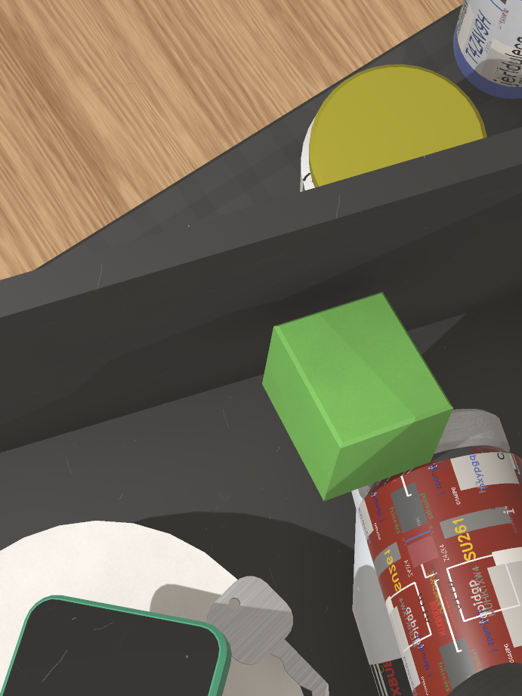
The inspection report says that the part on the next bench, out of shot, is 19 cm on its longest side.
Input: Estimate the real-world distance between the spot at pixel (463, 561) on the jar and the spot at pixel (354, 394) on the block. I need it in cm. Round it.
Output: Approx. 7 cm.
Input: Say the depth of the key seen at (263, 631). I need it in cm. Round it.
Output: Approx. 46 cm.
